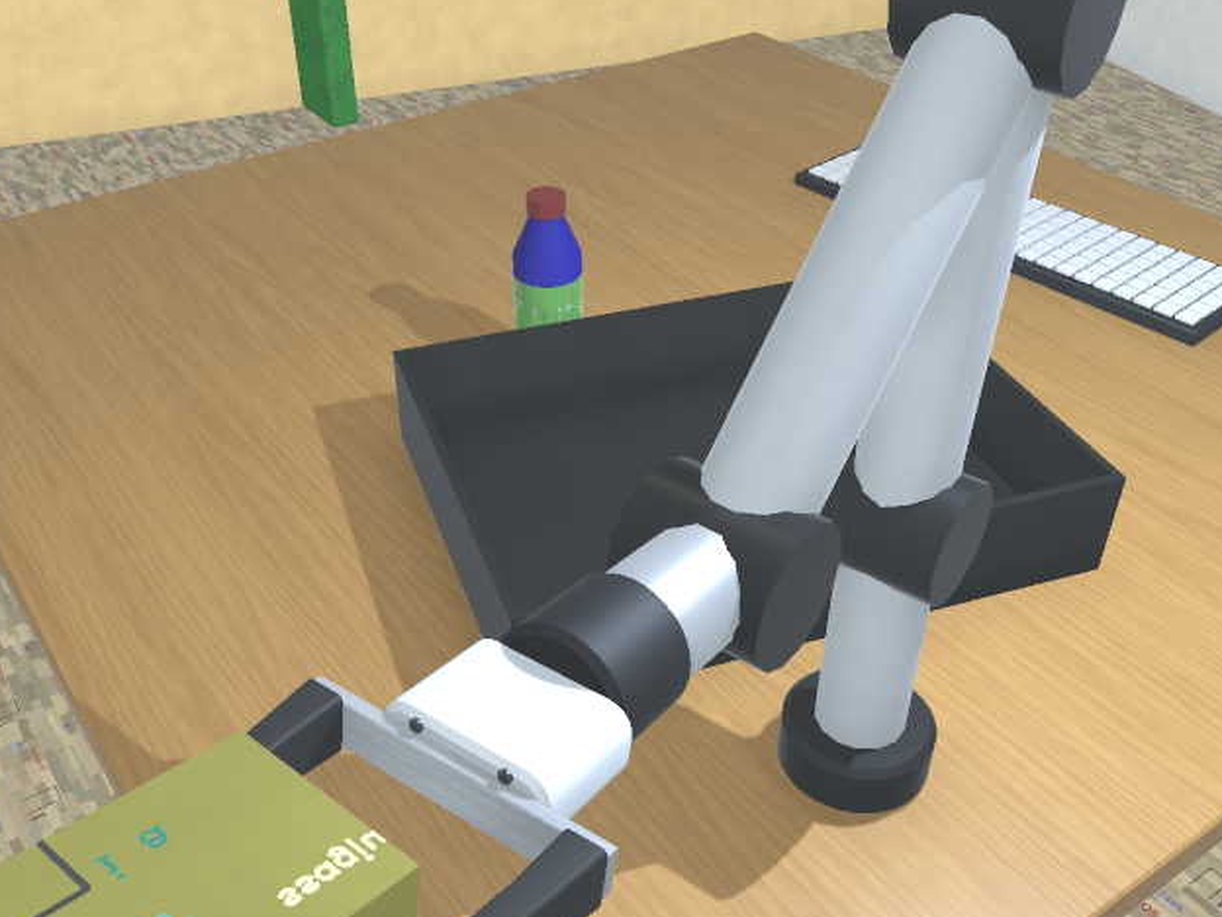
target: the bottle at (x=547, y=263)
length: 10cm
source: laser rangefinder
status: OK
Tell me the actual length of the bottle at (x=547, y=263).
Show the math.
Physical span ≈ 10.0 cm (as stated)
Answer: 10.0 cm
